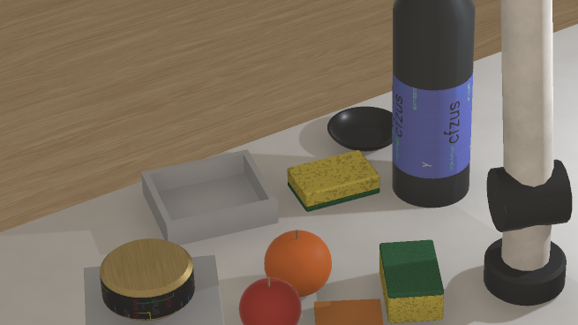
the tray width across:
0.13 m
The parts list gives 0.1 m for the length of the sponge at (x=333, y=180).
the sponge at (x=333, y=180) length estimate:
0.1 m
